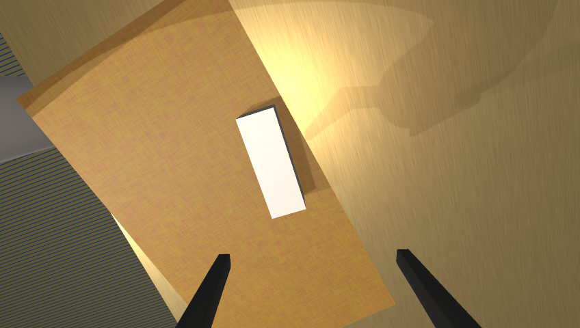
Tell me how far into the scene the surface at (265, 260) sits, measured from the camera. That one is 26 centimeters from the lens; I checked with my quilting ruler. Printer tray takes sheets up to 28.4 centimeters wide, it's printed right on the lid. 26 centimeters.
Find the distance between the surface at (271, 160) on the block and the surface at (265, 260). 10.8 centimeters.
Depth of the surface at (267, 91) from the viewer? 21.5 centimeters.
